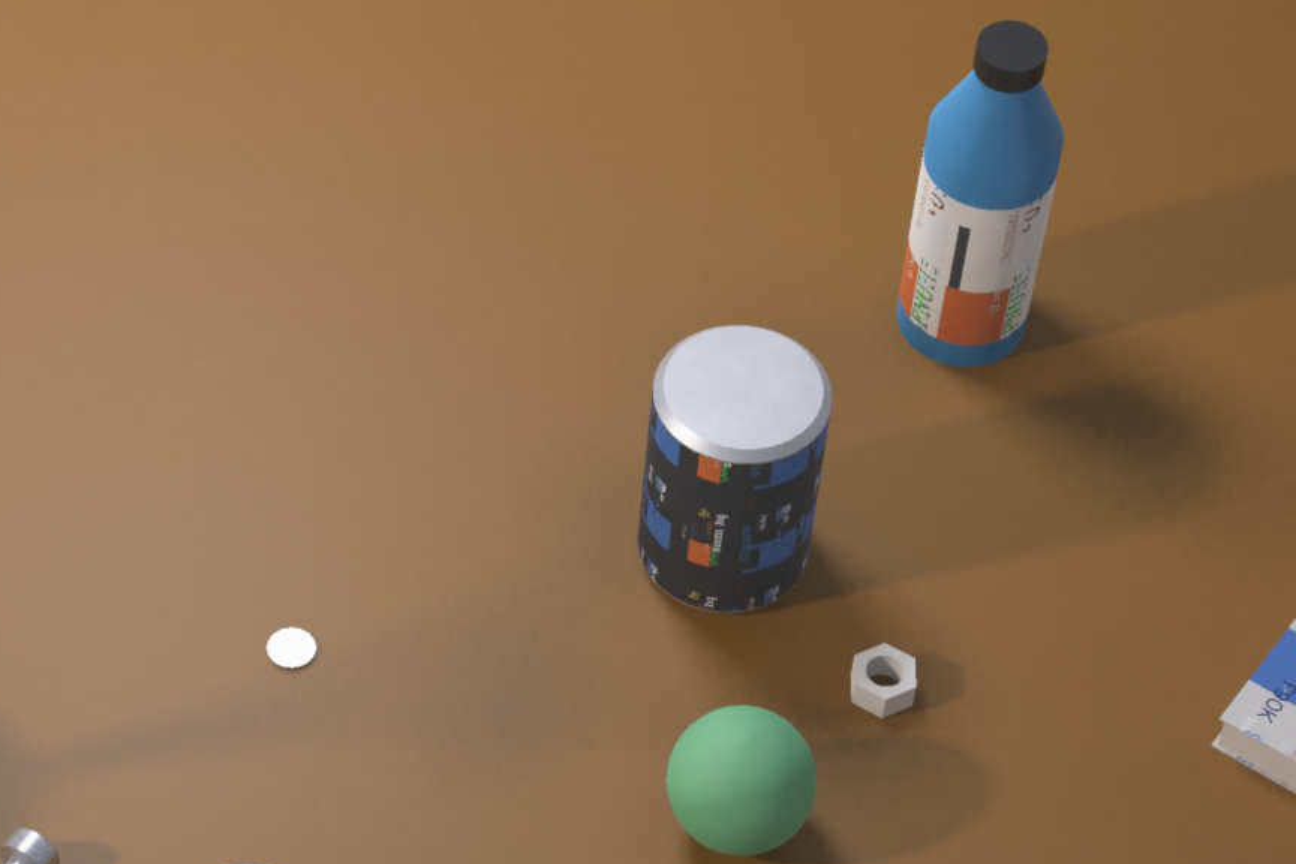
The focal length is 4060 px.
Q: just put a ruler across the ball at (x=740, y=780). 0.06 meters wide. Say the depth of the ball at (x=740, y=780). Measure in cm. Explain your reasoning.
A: True span = 6.0 cm, as given
Endpoints: (667, 780), (815, 780)
Span in pixels = 815 − 667 = 148 px
Distance from the camera = focal length × true span / span in pixels = 4060 × 6.0 / 148 = 164.6 cm
